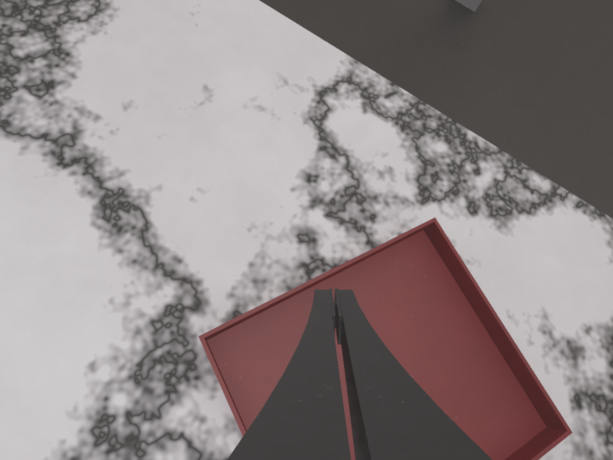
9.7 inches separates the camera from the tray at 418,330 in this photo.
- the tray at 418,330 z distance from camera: 9.7 inches
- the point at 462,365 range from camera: 9.6 inches
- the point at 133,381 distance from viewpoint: 8.5 inches
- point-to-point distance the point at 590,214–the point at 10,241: 15.3 inches
